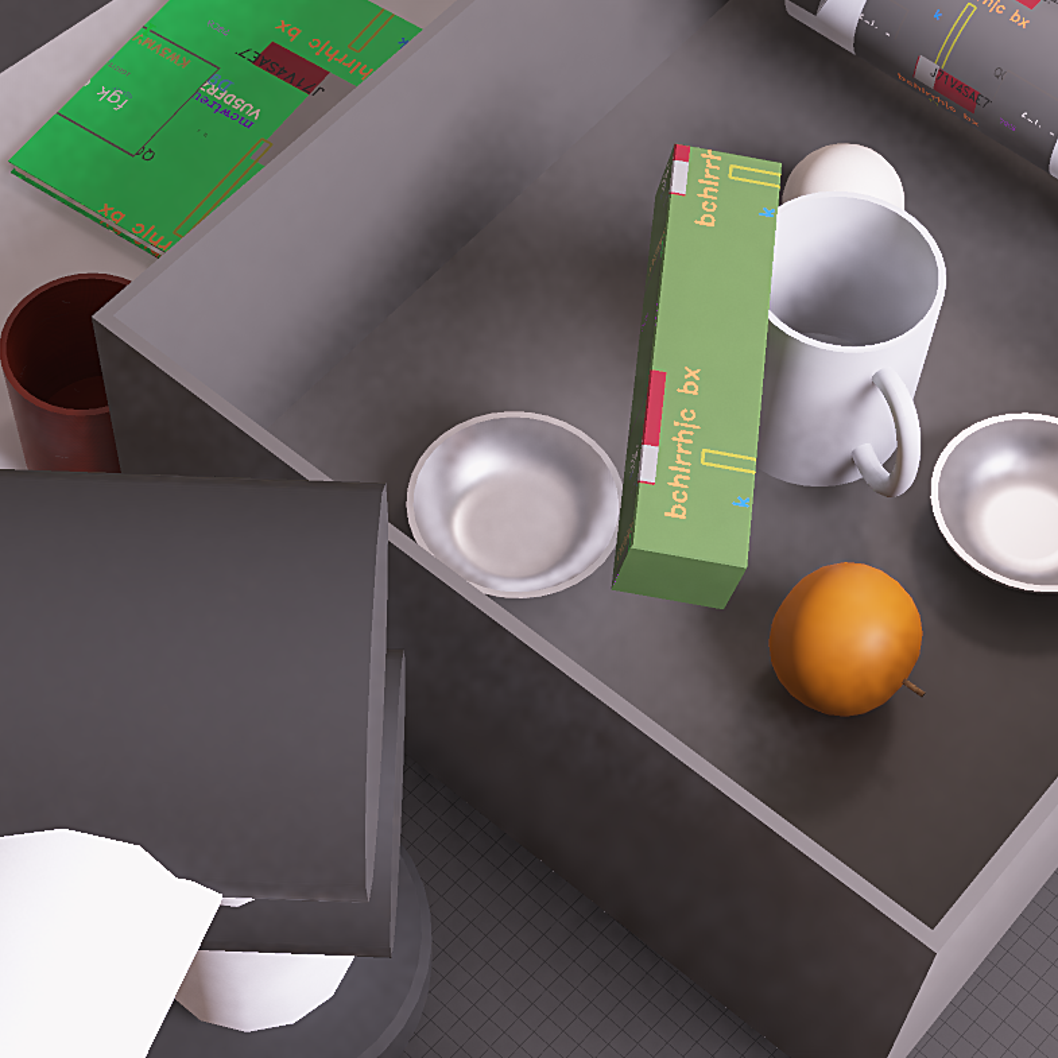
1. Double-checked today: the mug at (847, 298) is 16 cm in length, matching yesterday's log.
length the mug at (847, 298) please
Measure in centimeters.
16 centimetres
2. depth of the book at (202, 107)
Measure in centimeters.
153.4 centimetres
